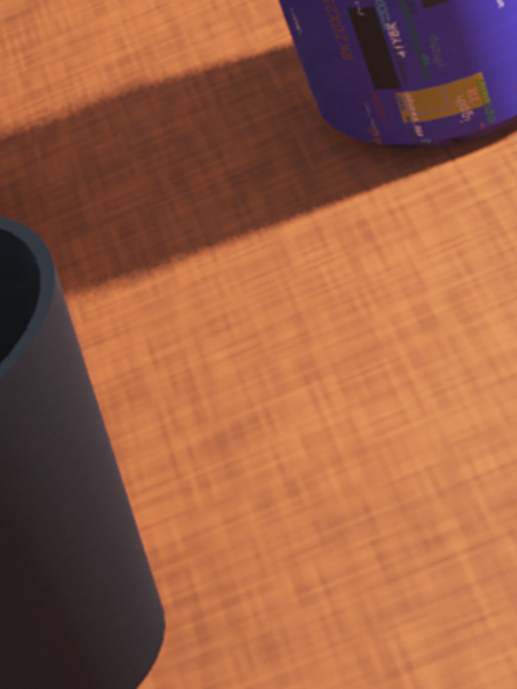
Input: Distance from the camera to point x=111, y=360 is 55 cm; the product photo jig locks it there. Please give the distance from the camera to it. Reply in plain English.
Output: That's 55 cm.
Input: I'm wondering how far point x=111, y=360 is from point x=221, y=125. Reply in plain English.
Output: Straight line: 10 cm.
